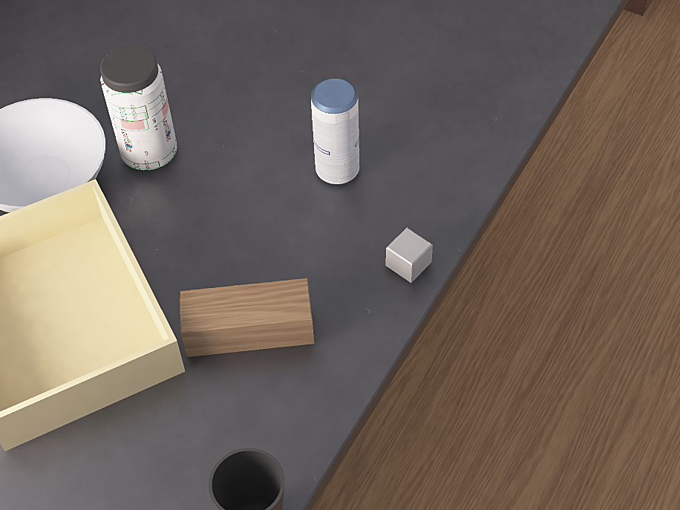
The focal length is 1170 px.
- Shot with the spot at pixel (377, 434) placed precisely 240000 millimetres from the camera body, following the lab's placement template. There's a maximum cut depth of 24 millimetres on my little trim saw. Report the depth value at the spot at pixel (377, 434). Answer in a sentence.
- It looks closer to 1886 millimetres, so I'd double-check that 240000 millimetres.
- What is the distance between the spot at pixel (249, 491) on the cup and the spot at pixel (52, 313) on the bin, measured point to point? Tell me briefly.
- Straight line: 323 millimetres.
